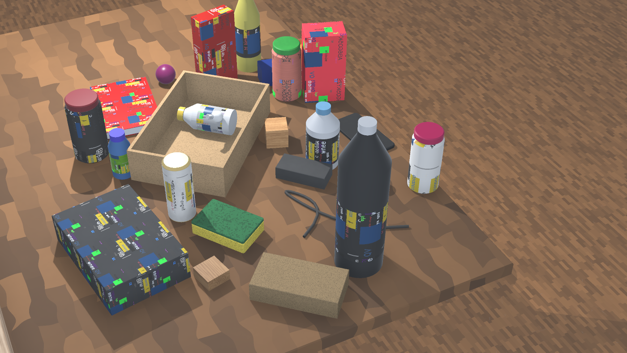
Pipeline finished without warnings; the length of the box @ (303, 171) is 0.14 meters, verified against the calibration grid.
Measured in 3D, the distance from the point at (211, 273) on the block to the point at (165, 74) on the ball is 0.8 meters.
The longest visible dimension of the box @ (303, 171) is 0.14 meters.
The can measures 0.06 meters across.
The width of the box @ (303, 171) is 0.07 meters.
